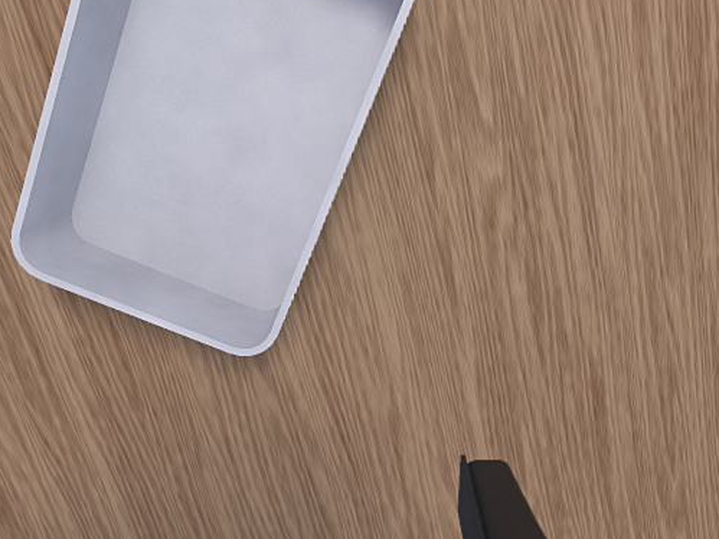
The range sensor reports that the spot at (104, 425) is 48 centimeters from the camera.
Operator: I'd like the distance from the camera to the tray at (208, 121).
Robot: 41 centimeters
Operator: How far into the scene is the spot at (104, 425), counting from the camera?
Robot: 48 centimeters
